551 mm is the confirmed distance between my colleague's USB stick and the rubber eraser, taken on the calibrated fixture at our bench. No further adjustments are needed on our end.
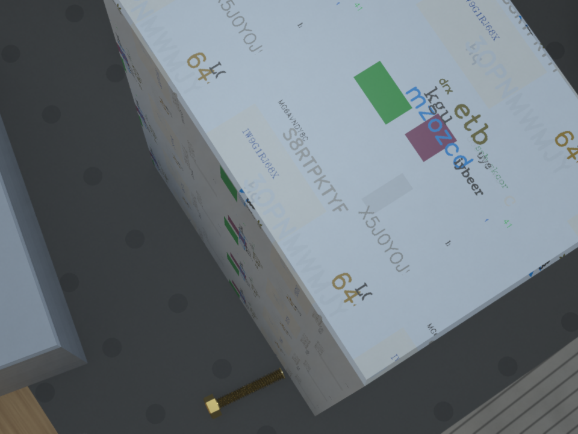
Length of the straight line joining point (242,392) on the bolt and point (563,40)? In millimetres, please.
157
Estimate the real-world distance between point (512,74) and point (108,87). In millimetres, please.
196
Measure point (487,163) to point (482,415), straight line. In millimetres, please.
844
